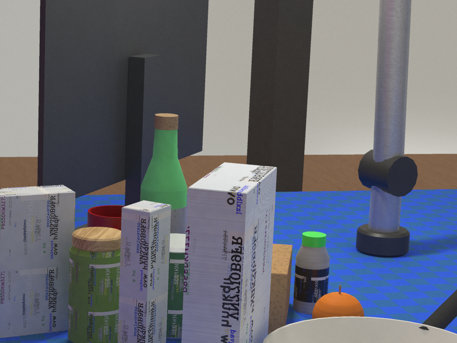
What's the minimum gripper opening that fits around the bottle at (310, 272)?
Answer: about 0.04 meters
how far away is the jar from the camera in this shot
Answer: about 1.32 meters
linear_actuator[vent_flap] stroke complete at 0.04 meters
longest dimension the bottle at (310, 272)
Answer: about 0.1 meters
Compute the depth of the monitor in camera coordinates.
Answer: about 1.71 meters
